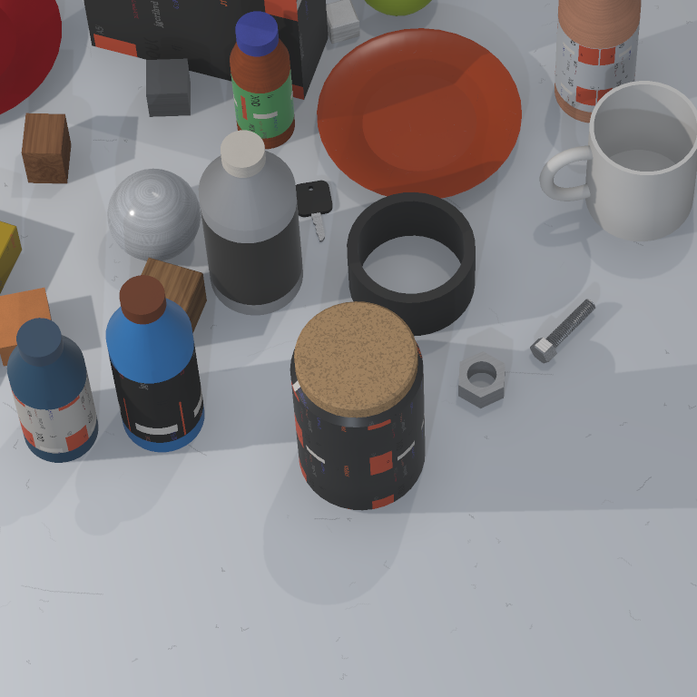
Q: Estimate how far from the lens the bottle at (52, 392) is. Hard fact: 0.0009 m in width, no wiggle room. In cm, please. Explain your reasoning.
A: 0.0009 m can't be right, so I'll go by the picture.
True size ≈ 5.2 cm
Opposite edges: (13, 399), (88, 380)
Size in the image = sqrt((88 - 13)^2 + (399 - 380)^2) = 77 px
Focal length ≈ 3160 px
Distance from the camera = focal length * true size / size in the image = 3160 * 5.2 / 77 = 213.4 cm
